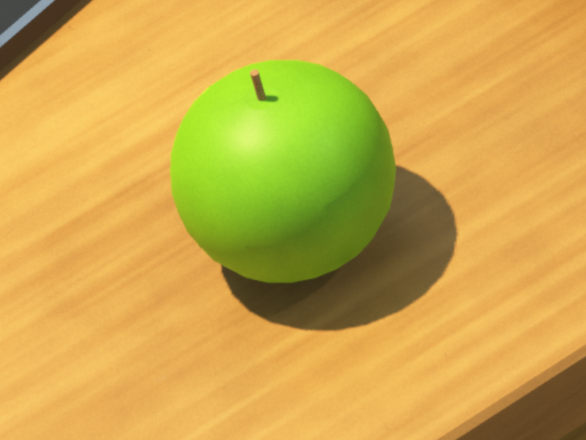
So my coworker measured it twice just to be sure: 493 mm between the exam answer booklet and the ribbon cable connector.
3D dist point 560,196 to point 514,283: 35 mm
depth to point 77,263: 877 mm
